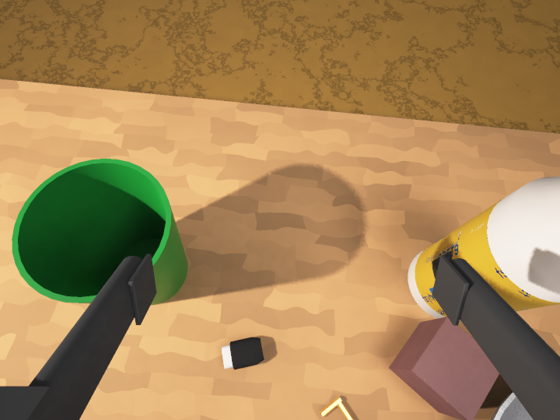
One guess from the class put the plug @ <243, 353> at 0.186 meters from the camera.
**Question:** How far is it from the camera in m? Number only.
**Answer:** 0.261

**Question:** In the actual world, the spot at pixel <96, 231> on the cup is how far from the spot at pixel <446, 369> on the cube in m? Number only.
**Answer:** 0.258

